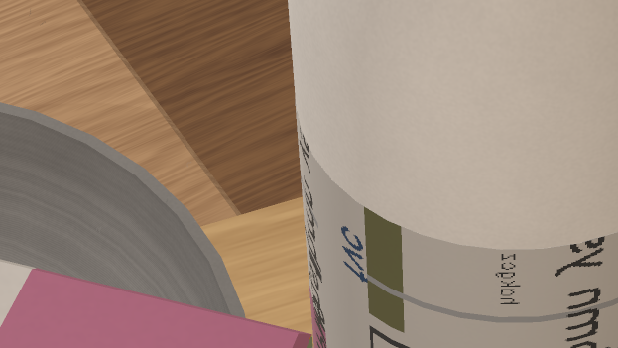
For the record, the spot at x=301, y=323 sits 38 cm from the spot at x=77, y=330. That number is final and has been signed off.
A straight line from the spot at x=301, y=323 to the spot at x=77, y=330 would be 38 cm long.
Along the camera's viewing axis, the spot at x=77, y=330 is 17 cm out.
